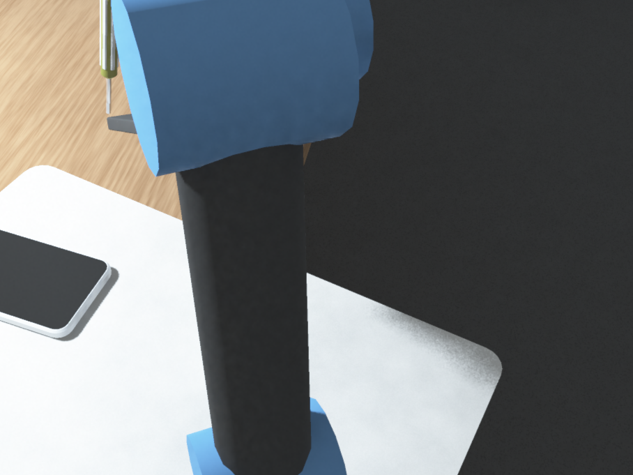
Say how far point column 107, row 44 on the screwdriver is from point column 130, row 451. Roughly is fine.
28 centimetres
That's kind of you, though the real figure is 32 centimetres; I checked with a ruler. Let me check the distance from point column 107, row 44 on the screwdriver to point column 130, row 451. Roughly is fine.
32 centimetres
